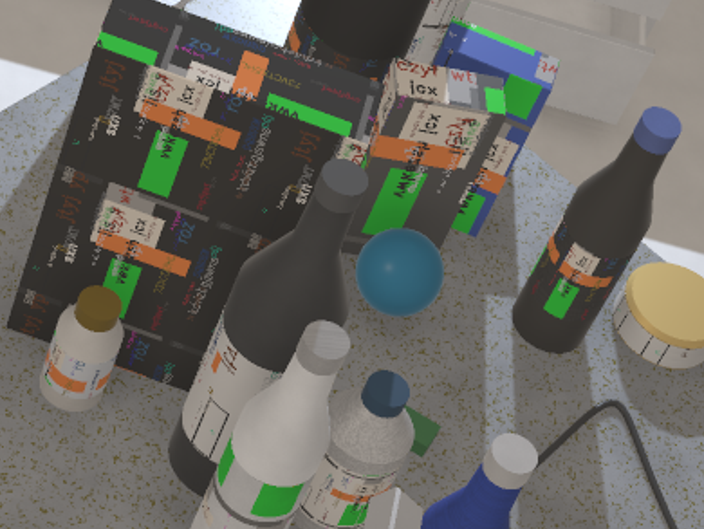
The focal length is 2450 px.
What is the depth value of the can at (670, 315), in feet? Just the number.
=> 6.2
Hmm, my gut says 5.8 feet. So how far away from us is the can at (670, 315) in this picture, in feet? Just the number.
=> 6.2
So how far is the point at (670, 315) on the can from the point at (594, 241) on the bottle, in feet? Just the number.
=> 0.5
